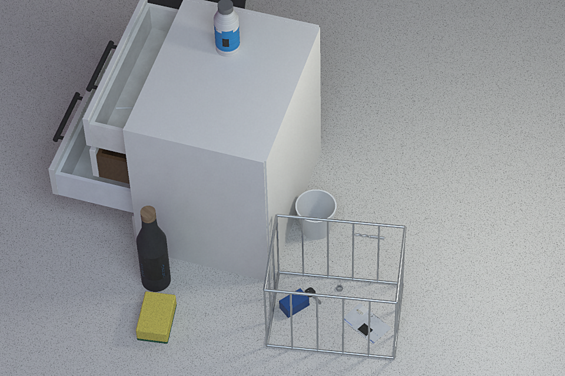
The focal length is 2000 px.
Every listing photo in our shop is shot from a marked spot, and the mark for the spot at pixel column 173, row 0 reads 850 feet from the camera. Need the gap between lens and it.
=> It looks closer to 14.8 feet, so I'd double-check that 850 feet.
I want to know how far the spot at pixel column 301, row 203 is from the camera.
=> around 13.4 feet
